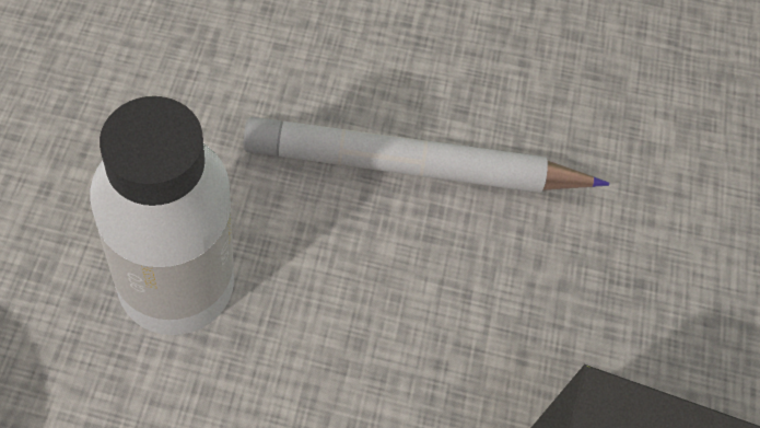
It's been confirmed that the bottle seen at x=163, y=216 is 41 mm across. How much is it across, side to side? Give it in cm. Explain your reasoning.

Physical size = 4.1 cm (your figure)
Answer: 4.1 cm
